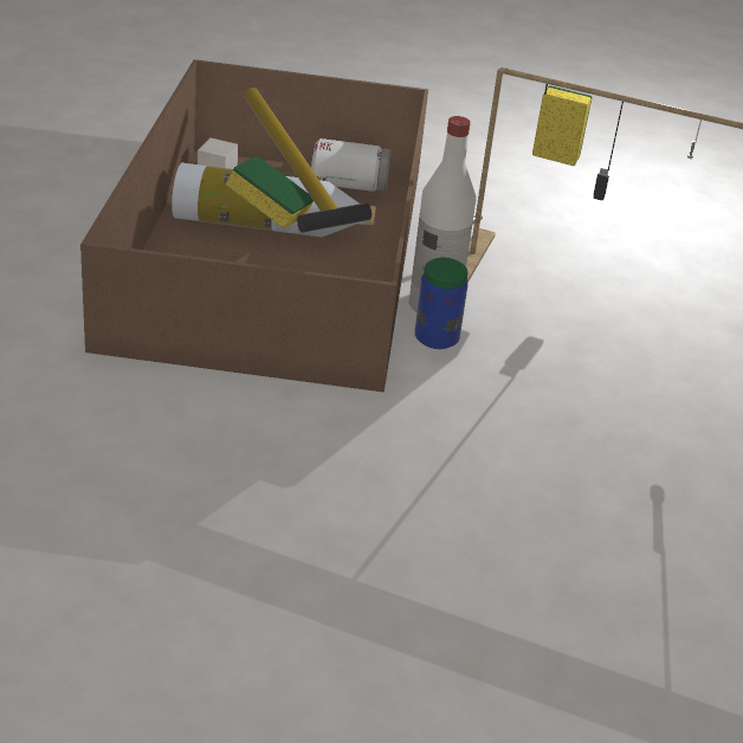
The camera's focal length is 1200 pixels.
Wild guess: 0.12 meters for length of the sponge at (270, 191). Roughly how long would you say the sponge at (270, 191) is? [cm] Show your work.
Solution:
Depth ≈ 176.4 cm
Edges: (235, 165), (300, 214)
Size in pixels = √((300 − 235)² + (214 − 165)²) = 81 px
Physical size = depth × size in pixels / focal length = 176.4 × 81 / 1200 = 11.9 cm
